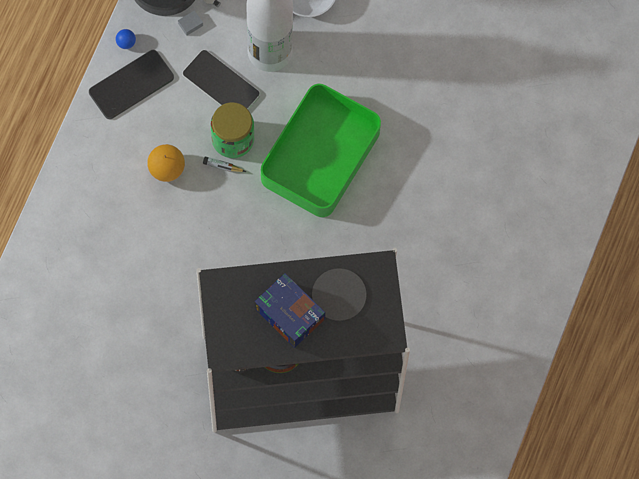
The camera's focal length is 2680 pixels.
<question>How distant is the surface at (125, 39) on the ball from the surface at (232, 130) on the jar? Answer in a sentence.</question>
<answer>Going straight from the surface at (232, 130) on the jar to the surface at (125, 39) on the ball covers 0.31 metres.</answer>
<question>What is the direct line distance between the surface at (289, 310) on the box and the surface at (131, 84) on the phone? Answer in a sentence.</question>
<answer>The segment joining the surface at (289, 310) on the box and the surface at (131, 84) on the phone has a length of 0.82 metres.</answer>
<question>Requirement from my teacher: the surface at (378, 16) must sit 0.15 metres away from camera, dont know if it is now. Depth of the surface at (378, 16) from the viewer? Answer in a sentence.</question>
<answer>In camera coordinates, the surface at (378, 16) has a depth of 5.3 metres.</answer>
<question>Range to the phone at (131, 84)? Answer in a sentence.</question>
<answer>In camera coordinates, the phone at (131, 84) has a depth of 5.24 metres.</answer>
